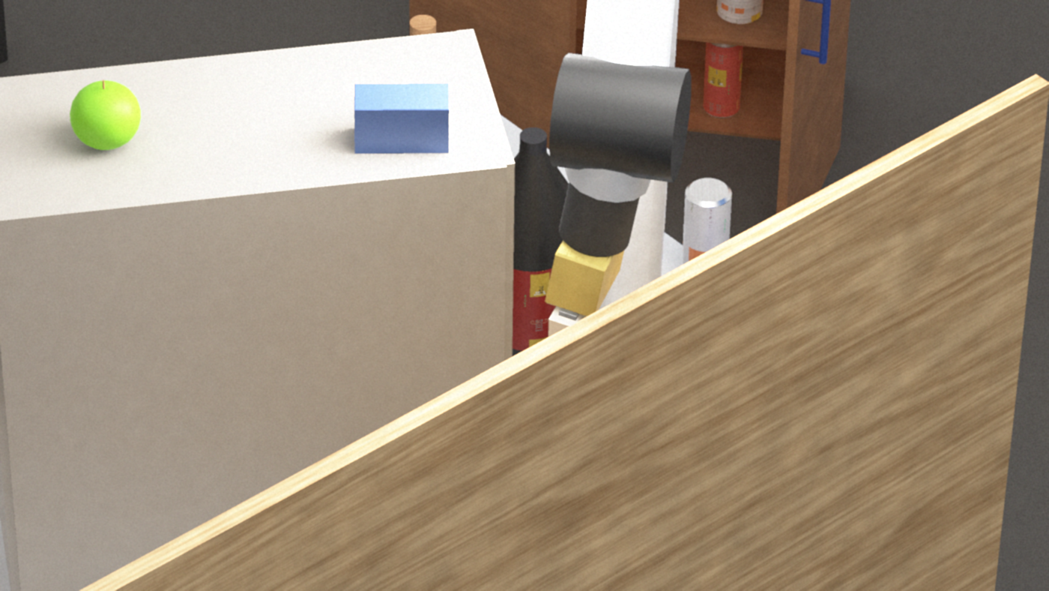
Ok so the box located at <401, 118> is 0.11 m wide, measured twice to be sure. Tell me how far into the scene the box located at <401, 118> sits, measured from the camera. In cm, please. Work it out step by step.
Real span = 11.0 cm (from the question)
Edges: (354, 118), (449, 118)
Span in pixels = 449 - 354 = 95 px
Focal length ~ 4380 px
Distance from the camera = focal length * real span / span in pixels = 4380 * 11.0 / 95 = 507.2 cm
